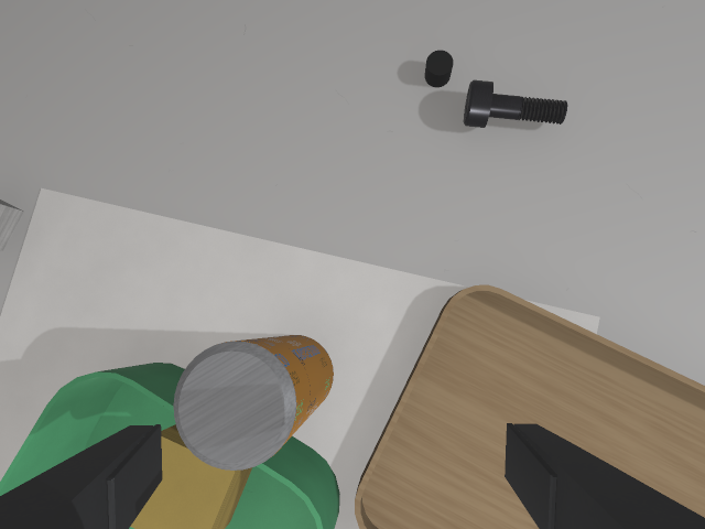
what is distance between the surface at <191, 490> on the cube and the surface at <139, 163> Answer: 0.235 m
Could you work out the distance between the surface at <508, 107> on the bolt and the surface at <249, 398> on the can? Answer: 0.25 m
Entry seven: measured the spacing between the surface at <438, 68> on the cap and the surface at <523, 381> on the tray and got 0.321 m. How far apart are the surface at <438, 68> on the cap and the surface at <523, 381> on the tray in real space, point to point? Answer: 0.321 m
